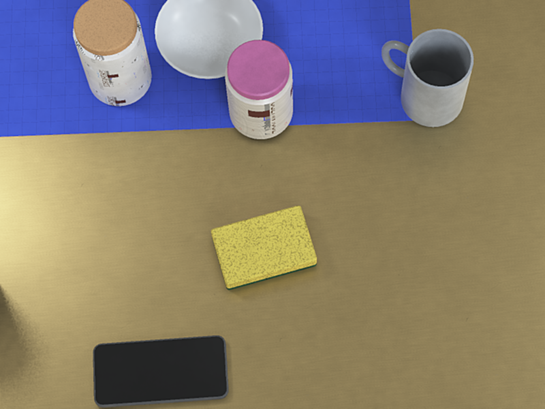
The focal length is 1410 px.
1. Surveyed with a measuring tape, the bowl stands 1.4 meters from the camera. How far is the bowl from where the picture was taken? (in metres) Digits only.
1.4
